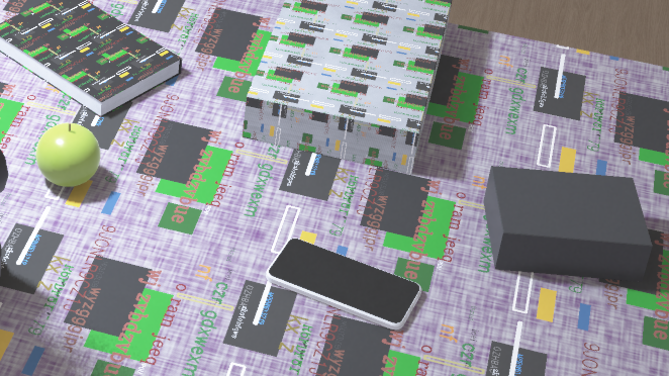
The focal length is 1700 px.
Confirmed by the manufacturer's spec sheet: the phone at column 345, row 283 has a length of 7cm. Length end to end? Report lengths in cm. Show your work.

Real span = 7.0 cm (as stated)
There's nothing to calculate: the length is 7.0 cm.
